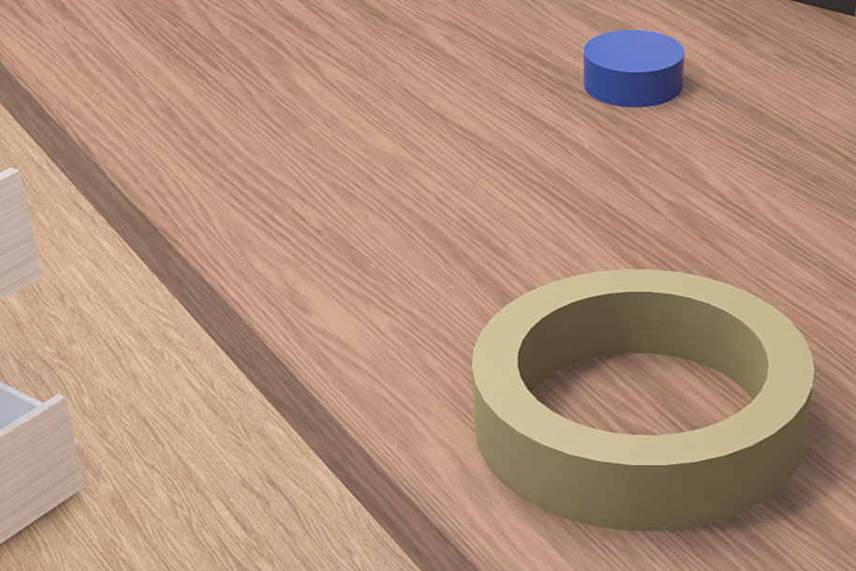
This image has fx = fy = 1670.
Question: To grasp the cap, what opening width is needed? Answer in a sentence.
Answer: Edge to edge, the cap spans 0.041 m.

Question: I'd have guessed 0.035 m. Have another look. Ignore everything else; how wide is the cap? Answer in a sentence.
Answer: The cap measures 0.041 m across.

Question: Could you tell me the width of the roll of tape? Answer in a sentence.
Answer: The roll of tape has a width of 0.099 m.

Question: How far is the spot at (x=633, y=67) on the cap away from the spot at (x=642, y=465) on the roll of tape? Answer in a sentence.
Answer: The direct distance between the spot at (x=633, y=67) on the cap and the spot at (x=642, y=465) on the roll of tape works out to 0.274 m.

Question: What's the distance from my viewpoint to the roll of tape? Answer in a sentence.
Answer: The roll of tape has a depth from the camera of 0.463 m.

